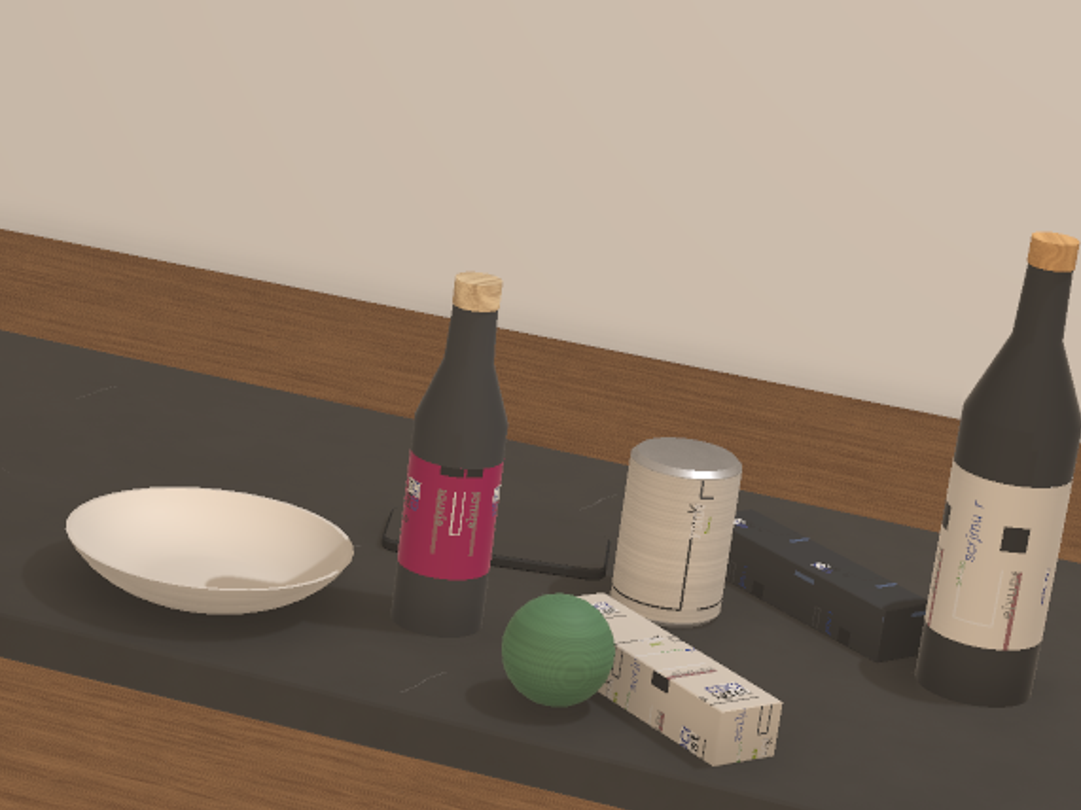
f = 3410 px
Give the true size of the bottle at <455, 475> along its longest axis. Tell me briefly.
The overall length of the bottle at <455, 475> works out to 0.24 metres.

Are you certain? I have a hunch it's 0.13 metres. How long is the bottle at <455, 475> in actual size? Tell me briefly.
The overall length of the bottle at <455, 475> works out to 0.24 metres.

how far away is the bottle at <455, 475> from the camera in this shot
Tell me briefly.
The camera sees the bottle at <455, 475> at a depth of 2.15 metres.

